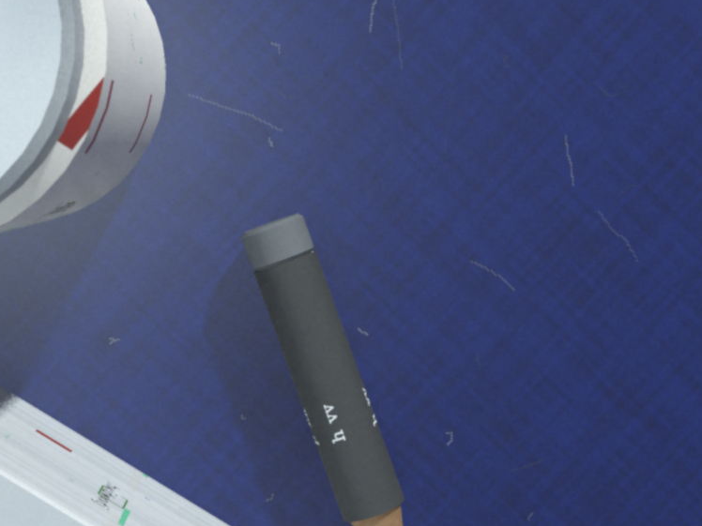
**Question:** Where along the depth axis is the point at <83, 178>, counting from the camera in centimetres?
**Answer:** Roughly 31.3cm.

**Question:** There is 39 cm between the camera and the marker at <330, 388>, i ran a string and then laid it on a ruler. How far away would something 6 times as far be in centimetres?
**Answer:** That would be 234cm.

